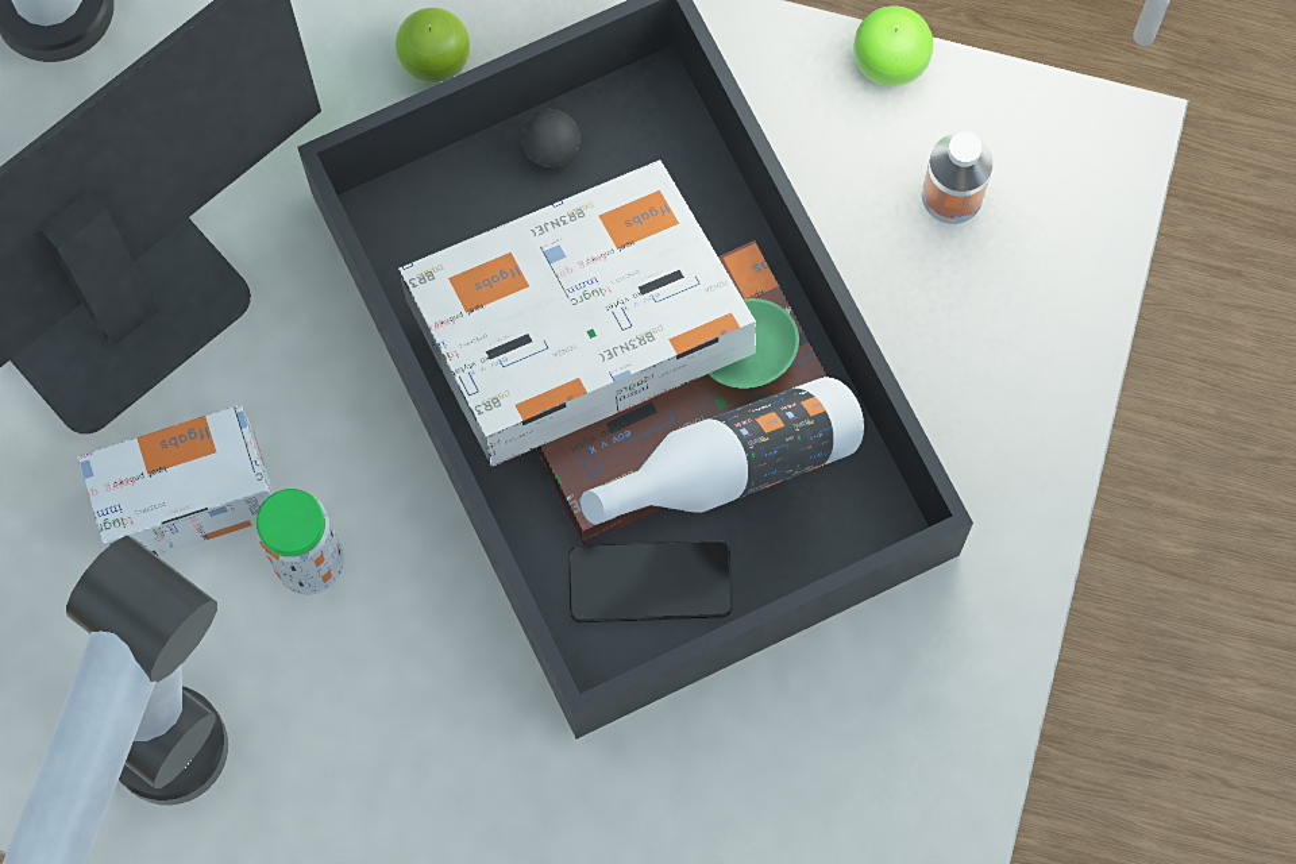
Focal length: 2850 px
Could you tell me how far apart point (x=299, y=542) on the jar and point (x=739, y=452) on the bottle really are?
about 1.3 ft

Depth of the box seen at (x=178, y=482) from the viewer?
about 8.5 ft

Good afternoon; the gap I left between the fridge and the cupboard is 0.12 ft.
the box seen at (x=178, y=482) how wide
about 0.5 ft

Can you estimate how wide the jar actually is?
about 0.2 ft

